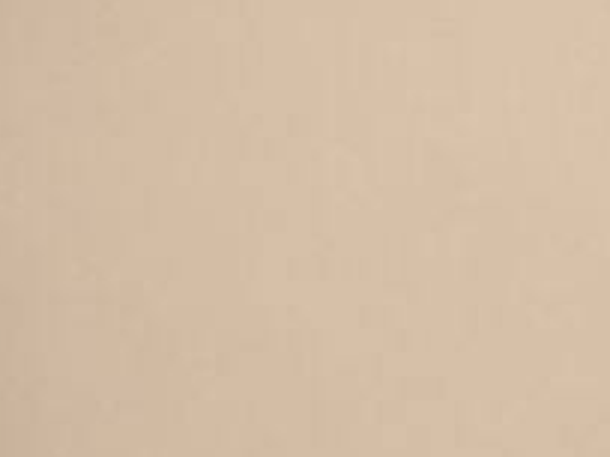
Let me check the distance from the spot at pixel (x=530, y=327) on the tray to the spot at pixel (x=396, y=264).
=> 1.3cm
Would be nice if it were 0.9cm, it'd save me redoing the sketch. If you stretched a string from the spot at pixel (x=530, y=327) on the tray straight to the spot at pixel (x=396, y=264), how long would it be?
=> 1.3cm
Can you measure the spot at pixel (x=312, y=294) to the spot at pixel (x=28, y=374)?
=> 2.6cm
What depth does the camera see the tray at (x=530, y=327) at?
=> 11.8cm
